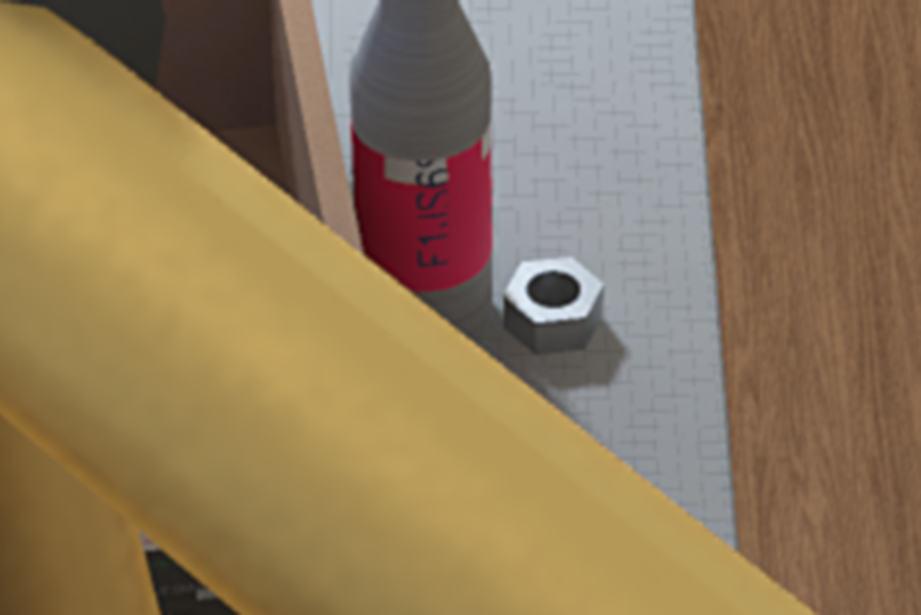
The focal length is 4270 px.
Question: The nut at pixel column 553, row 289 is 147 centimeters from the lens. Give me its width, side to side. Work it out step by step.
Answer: Depth ≈ 147.0 cm (from the question)
Opposite edges: (504, 306), (600, 306)
Size in pixels = 600 − 504 = 96 px
Actual size = depth × size in pixels ÷ focal length = 147.0 × 96 ÷ 4270 = 3.3 cm
